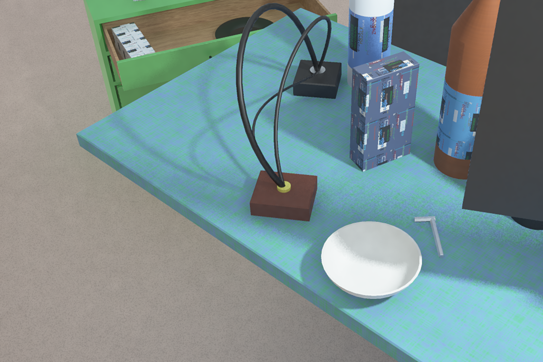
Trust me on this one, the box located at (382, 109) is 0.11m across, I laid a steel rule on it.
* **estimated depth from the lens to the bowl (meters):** 1.06
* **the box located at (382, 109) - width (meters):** 0.11
